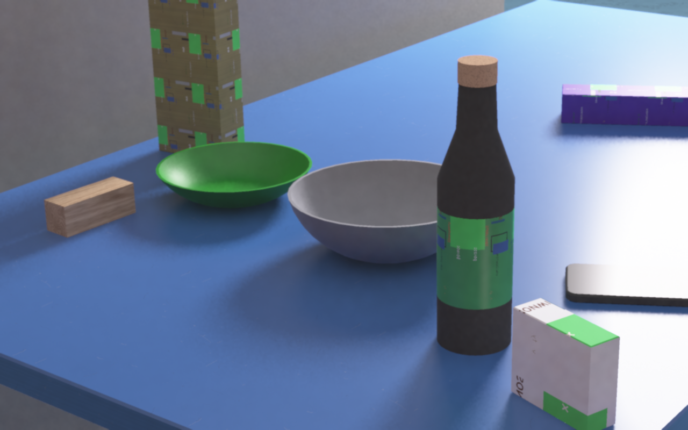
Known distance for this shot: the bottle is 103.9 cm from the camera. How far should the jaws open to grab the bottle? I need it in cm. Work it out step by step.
Depth = 103.9 cm (your figure)
Edges: (437, 205), (513, 205)
Apparent size = 513 - 437 = 76 px
Focal length ≈ 1360 px
Physical size = depth * apparent size / focal length = 103.9 * 76 / 1360 = 5.8 cm
